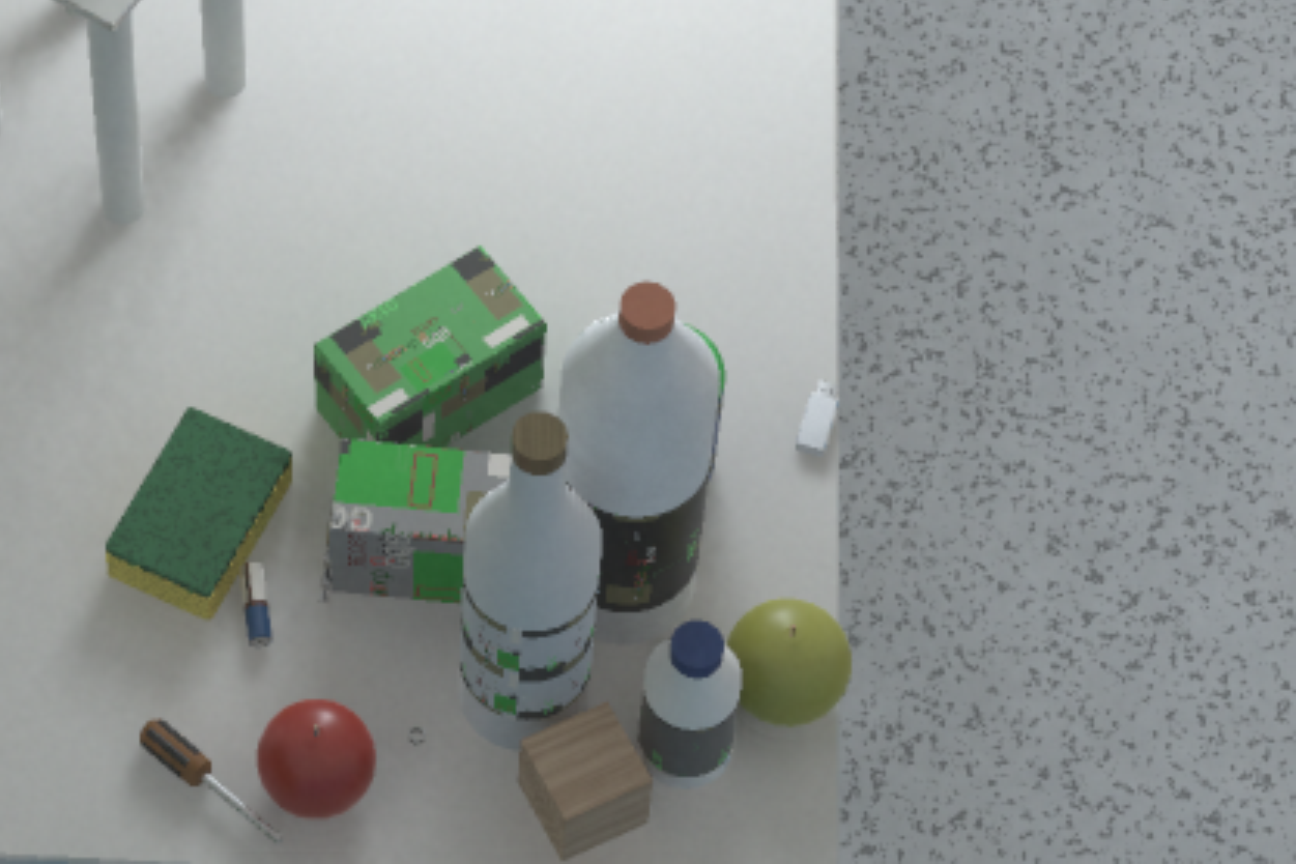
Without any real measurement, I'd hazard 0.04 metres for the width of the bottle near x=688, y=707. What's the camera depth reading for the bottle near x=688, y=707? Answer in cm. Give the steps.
Real size ≈ 5.2 cm
Endpoints: (641, 699), (734, 710)
Apparent size = √((734 - 641)² + (710 - 699)²) = 94 px
Focal length ≈ 4780 px
Depth = focal length · real size / apparent size = 4780 · 5.2 / 94 = 264.4 cm
